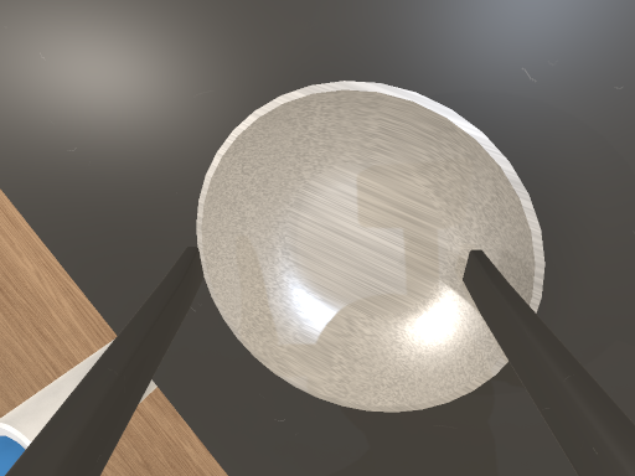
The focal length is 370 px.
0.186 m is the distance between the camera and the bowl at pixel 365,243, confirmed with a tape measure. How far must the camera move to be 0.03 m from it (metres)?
That would be 0.156 m.
